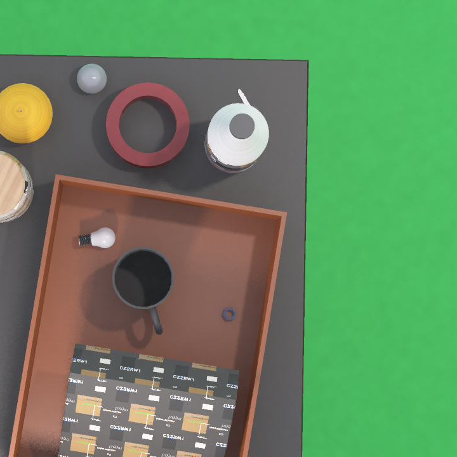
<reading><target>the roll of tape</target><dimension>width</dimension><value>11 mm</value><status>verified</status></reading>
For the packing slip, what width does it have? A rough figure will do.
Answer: Roughly 11cm. The 11 mm figure must have the wrong number or unit.
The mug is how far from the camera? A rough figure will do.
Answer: I'd estimate 281cm.
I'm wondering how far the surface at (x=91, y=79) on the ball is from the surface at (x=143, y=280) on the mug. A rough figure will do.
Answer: approx 28cm
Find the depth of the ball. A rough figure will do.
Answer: I'd say 278cm.
